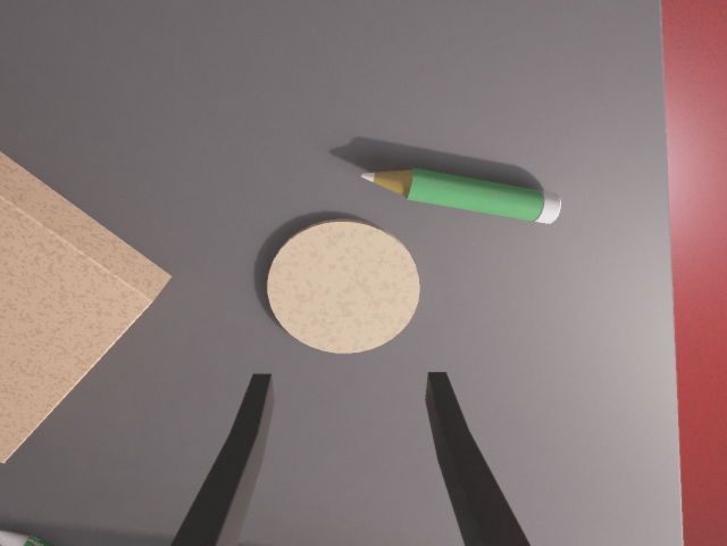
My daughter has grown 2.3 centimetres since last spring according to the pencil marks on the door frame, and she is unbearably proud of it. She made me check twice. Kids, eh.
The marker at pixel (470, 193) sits 21.5 centimetres from the camera.
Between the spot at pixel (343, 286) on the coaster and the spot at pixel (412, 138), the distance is 8.8 centimetres.
